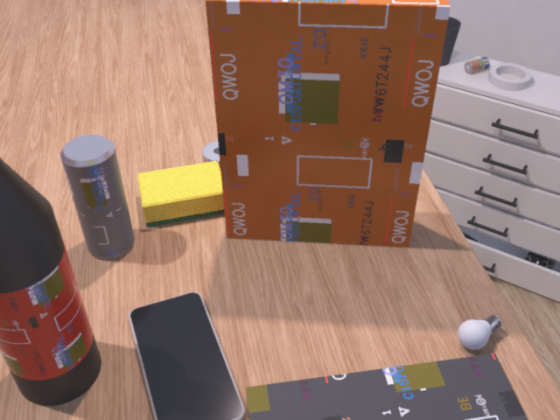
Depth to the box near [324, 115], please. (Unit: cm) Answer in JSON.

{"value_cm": 60.6}

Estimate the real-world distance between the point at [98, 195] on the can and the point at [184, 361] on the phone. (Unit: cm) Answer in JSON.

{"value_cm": 18.8}

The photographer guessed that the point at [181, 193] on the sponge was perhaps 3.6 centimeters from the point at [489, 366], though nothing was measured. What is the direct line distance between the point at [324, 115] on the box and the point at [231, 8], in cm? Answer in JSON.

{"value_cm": 13.3}

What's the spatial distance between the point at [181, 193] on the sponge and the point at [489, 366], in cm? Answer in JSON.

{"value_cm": 37.7}

